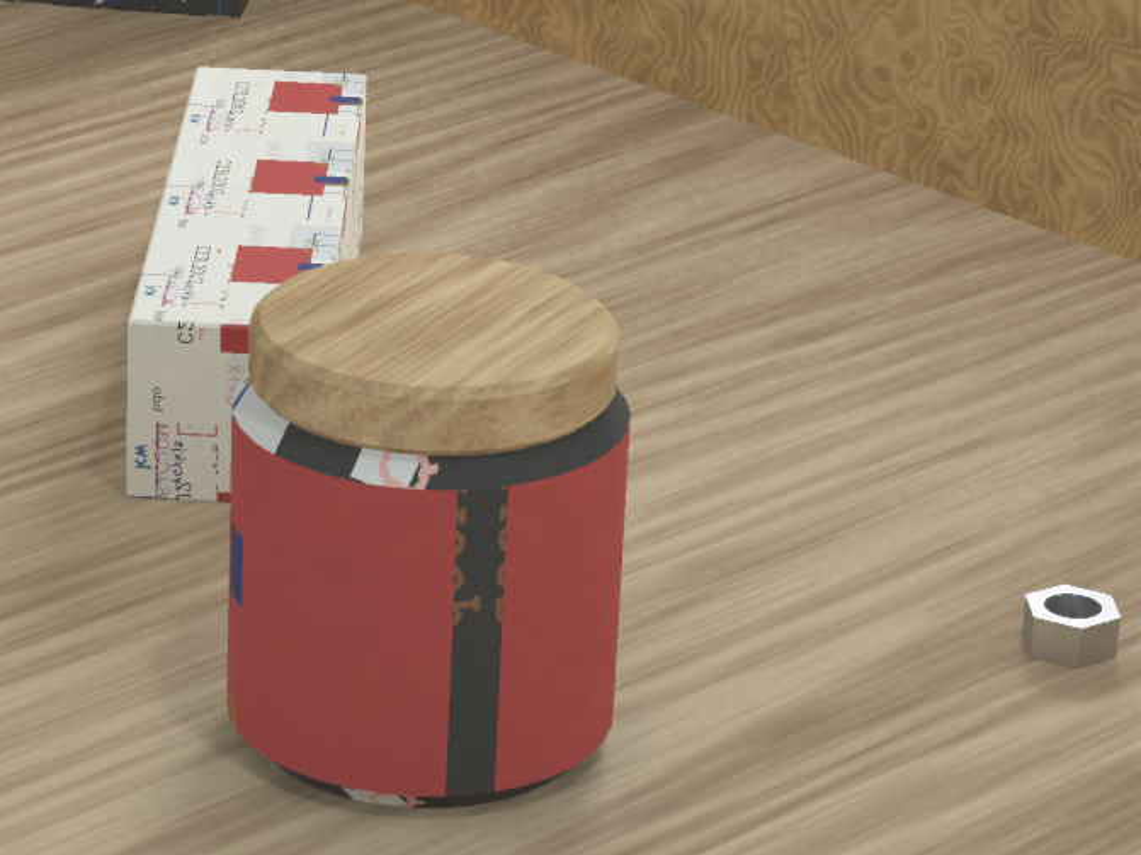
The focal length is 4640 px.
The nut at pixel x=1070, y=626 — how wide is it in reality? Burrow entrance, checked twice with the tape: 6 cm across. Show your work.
Depth ≈ 102.6 cm
Opposite edges: (1024, 621), (1117, 632)
Size in the image = √((1117 − 1024)² + (632 − 621)²) = 94 px
Actual size = depth × size in the image / focal length = 102.6 × 94 / 4640 = 2.1 cm
